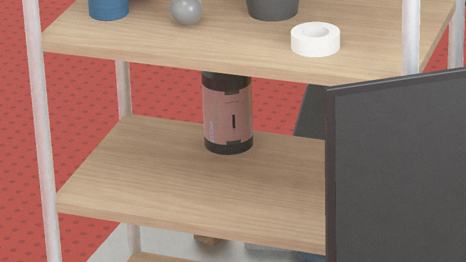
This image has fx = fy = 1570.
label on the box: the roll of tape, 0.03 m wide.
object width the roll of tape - 0.03 m
